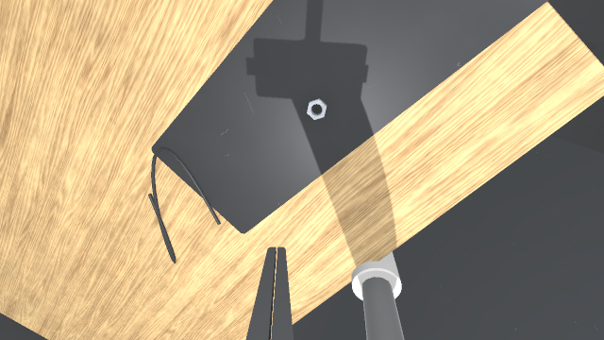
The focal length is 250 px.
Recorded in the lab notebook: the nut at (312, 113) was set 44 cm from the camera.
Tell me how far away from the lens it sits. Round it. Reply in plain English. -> Seen from the camera, the nut at (312, 113) lies at a depth of 44 cm.
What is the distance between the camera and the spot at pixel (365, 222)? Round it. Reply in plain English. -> Relative to the camera, the spot at pixel (365, 222) sits at a depth of 53 cm.
